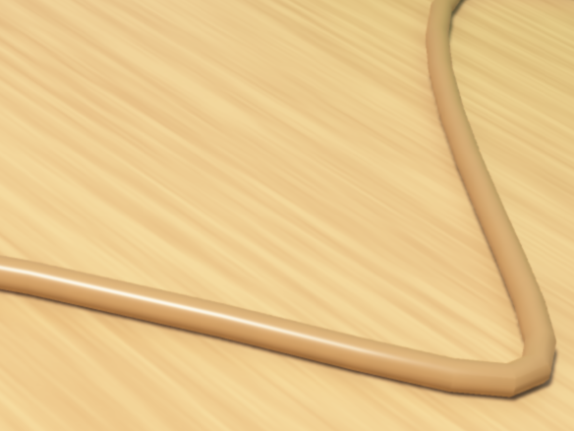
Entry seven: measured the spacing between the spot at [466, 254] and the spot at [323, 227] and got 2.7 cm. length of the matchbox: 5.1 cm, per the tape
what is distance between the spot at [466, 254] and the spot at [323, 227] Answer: 2.7 cm
